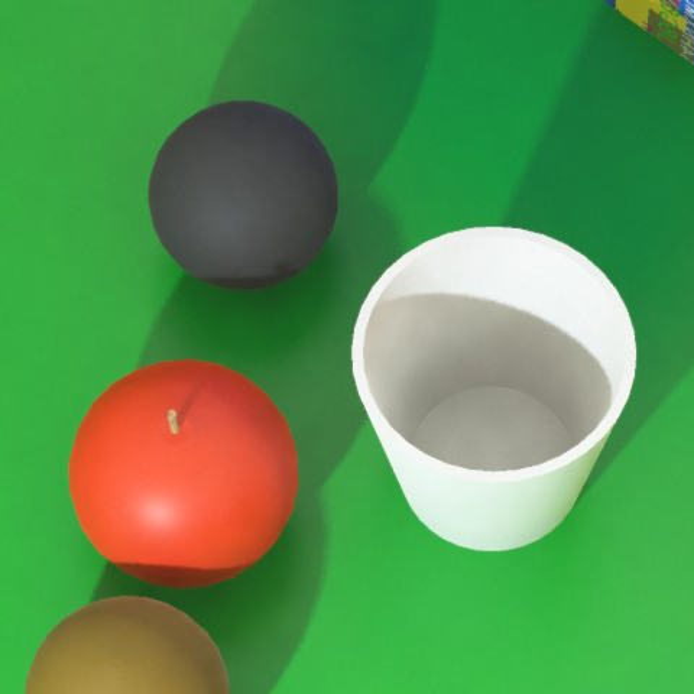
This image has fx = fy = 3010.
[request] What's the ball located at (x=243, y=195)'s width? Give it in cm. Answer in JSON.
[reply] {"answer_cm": 5.6}
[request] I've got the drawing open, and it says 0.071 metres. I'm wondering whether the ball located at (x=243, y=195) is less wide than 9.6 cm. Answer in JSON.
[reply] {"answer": true}
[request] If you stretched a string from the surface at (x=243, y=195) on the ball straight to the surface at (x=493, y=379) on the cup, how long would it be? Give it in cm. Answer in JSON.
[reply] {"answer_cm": 11.9}
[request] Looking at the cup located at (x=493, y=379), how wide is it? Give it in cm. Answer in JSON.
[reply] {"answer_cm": 9.7}
